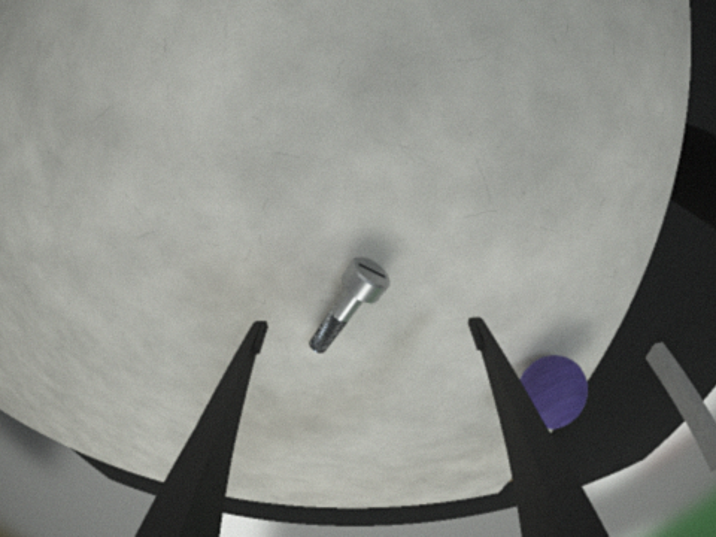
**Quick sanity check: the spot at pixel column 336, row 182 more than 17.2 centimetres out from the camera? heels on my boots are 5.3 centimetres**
no

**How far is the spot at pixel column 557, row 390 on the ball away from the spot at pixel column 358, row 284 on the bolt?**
~15.3 centimetres

